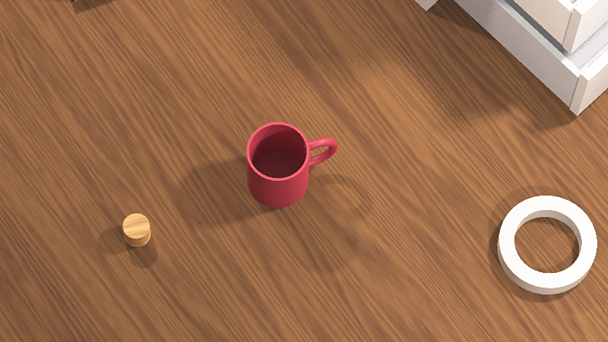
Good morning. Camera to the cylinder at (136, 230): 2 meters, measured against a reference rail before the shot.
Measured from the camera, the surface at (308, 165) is 2 meters away.
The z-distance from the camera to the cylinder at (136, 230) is 2 meters.
